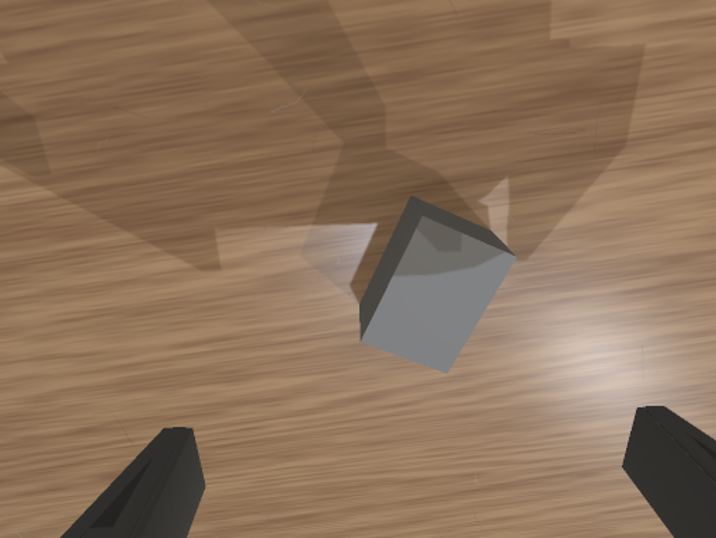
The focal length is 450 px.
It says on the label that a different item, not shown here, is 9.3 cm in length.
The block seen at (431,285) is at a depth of 12 cm.
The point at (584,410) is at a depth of 16 cm.
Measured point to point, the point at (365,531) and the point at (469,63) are 18 cm apart.
